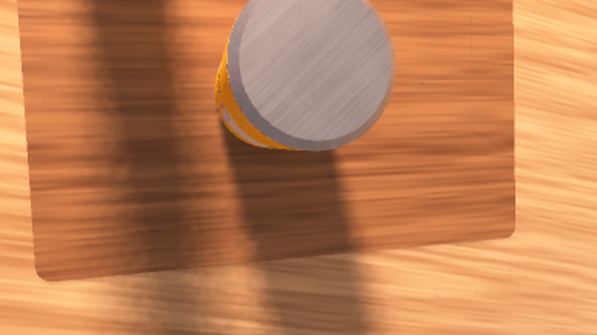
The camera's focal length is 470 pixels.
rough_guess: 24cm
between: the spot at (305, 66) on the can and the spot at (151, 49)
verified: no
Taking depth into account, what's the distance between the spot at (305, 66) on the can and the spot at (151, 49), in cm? 14
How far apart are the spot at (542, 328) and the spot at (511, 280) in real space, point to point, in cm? 4.7
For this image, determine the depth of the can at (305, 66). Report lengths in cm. 17.2
